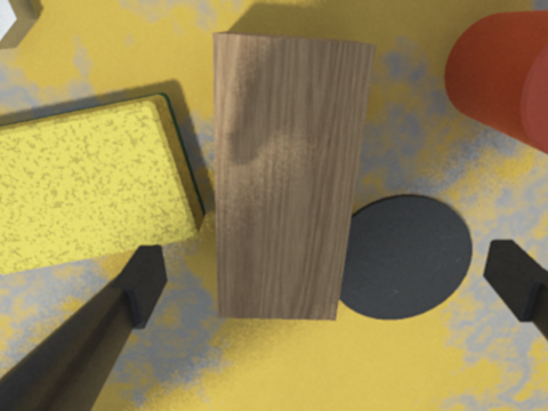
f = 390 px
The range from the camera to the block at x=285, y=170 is 7 in.
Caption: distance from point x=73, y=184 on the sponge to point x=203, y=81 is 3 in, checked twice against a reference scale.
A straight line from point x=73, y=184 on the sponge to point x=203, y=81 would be 3 in long.
